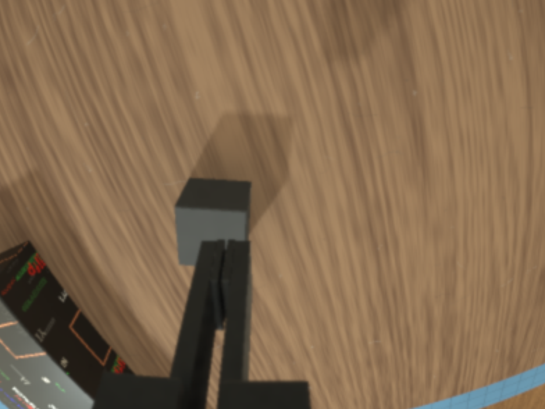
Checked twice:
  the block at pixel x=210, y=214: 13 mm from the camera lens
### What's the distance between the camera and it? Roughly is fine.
I think there's been a mix-up: it looks like 13 cm, not 13 mm.

